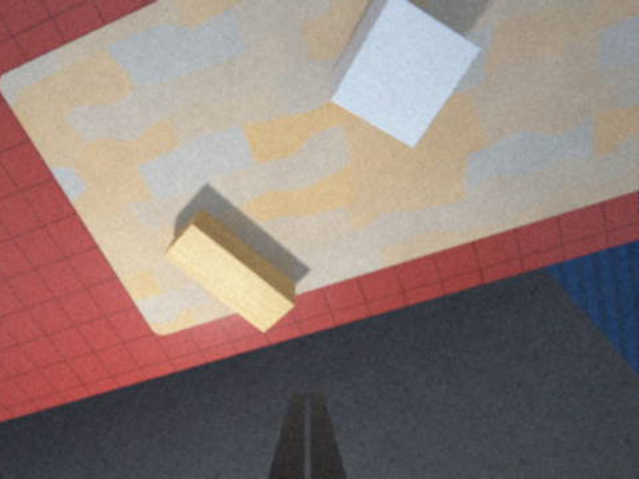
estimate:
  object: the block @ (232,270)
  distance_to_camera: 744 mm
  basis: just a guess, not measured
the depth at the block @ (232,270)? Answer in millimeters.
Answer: 471 mm
